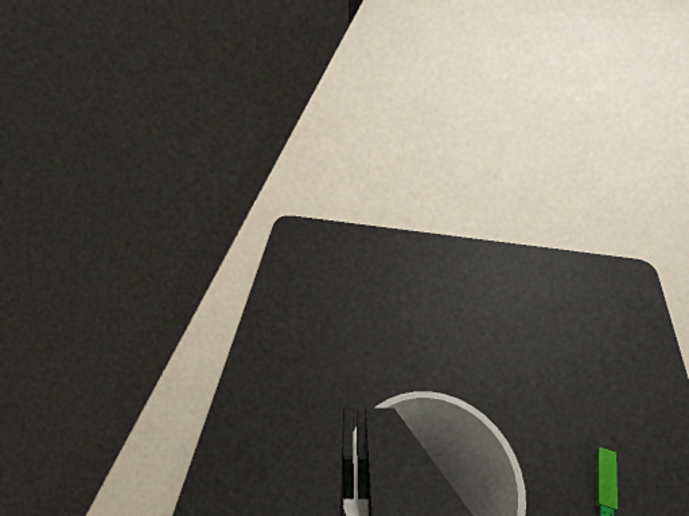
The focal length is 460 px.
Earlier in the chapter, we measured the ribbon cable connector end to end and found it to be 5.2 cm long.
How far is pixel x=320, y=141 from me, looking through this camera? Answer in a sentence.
Pixel x=320, y=141 is at a depth of 48.4 cm.

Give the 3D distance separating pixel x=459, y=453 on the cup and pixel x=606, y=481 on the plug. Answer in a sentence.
As the crow flies, pixel x=459, y=453 on the cup to pixel x=606, y=481 on the plug is 11.8 cm.

